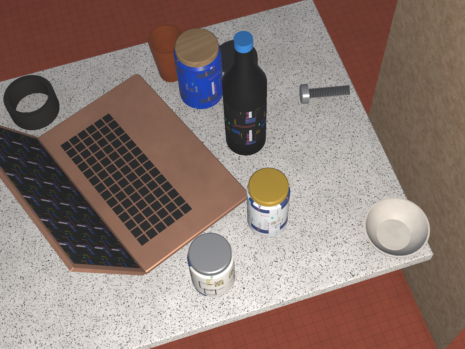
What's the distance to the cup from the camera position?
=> About 144 cm.
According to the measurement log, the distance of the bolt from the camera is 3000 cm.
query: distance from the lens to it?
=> Roughly 142 cm. The 3000 cm figure must have the wrong number or unit.
